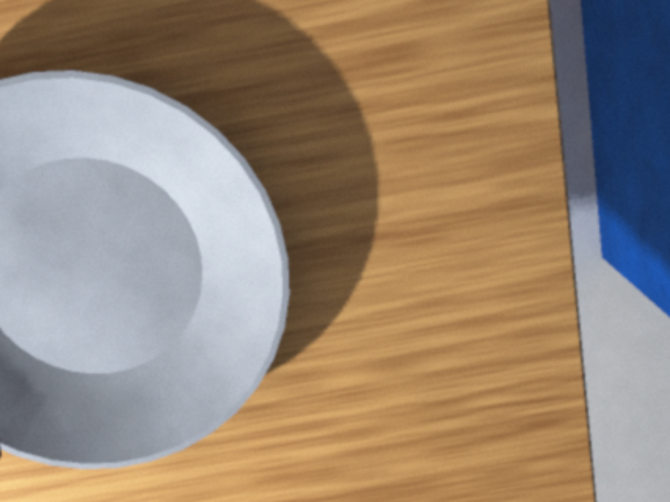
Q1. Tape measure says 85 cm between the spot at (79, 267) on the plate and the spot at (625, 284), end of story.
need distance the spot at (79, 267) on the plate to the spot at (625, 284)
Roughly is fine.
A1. 85 cm

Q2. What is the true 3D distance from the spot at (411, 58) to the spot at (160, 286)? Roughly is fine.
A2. Around 12 cm

